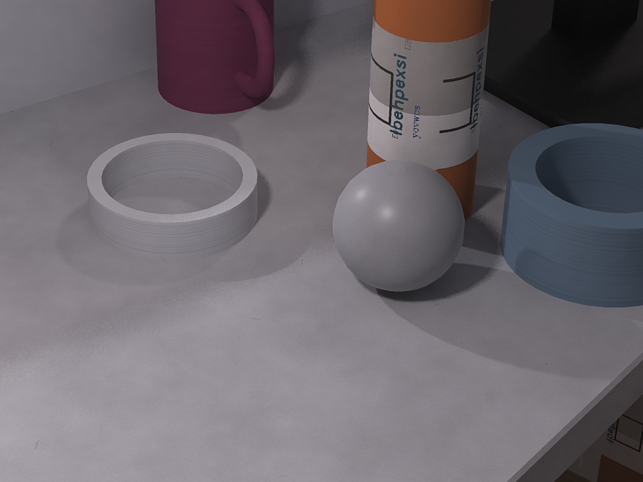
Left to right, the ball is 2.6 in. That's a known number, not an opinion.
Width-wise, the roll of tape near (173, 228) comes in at 3.6 in.
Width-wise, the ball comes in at 2.6 in.
